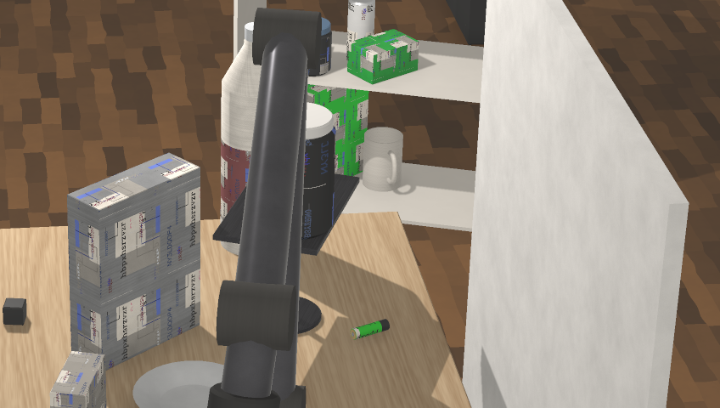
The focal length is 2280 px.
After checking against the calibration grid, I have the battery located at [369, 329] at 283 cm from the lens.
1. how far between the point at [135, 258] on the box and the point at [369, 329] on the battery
Straight line: 32 cm.
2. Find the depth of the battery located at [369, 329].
According to the information above, 283 cm.
